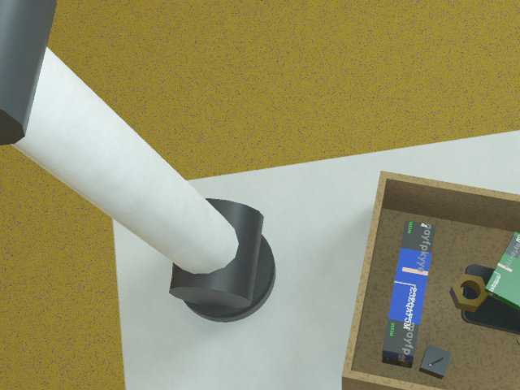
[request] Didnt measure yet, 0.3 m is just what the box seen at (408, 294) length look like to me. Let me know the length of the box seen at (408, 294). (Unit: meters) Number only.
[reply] 0.181
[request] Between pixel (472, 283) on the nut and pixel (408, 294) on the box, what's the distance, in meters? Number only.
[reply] 0.079
